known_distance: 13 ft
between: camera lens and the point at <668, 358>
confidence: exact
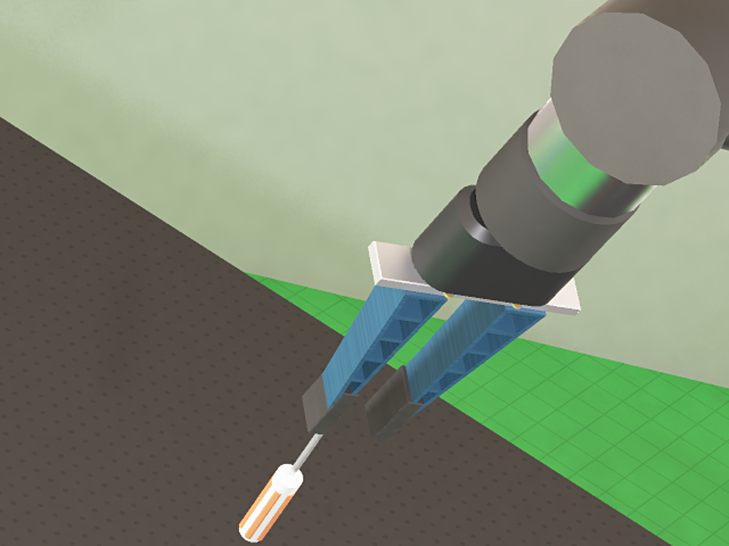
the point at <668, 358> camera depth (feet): 13
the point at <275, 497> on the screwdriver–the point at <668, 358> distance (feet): 7.8
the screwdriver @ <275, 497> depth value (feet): 5.3
